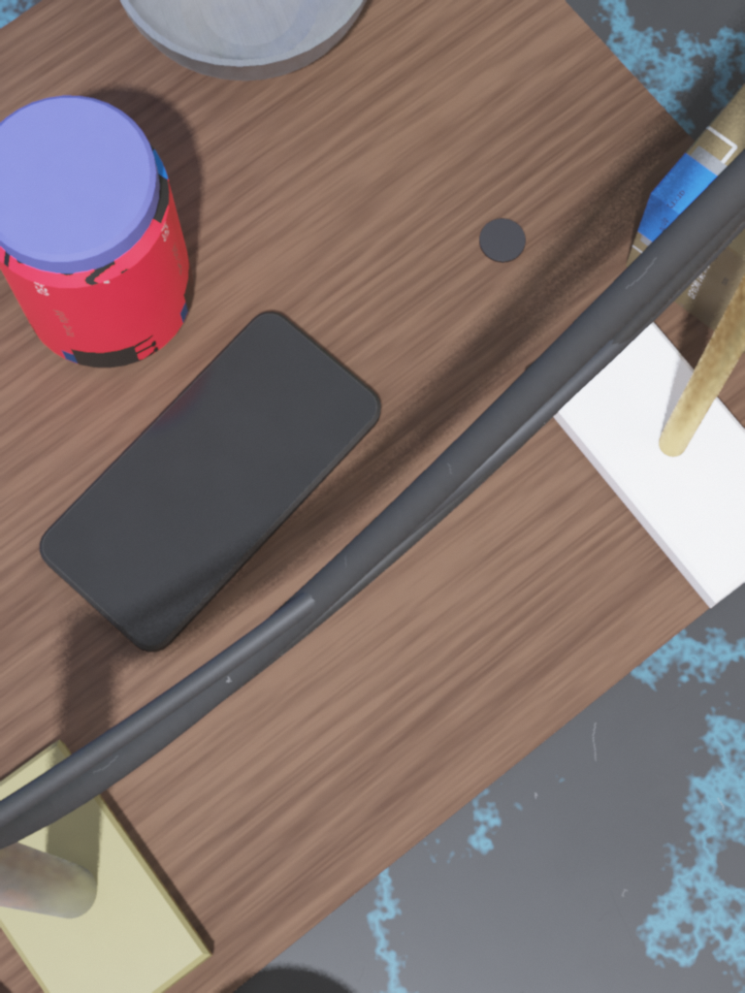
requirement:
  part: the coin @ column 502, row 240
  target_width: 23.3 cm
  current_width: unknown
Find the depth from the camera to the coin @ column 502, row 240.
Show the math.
Physical size ≈ 2.0 cm
Opposite edges: (479, 240), (525, 240)
Size in pixels = 525 − 479 = 46 px
Focal length ≈ 1730 px
Distance = focal length × physical size ÷ size in pixels = 1730 × 2.0 ÷ 46 = 75.2 cm
